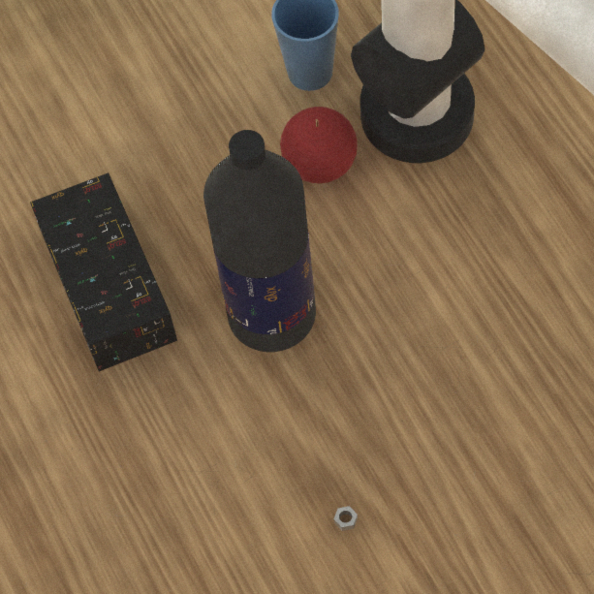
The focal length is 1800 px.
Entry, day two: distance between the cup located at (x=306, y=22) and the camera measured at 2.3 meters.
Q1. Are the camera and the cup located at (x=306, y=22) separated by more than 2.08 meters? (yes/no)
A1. Yes.

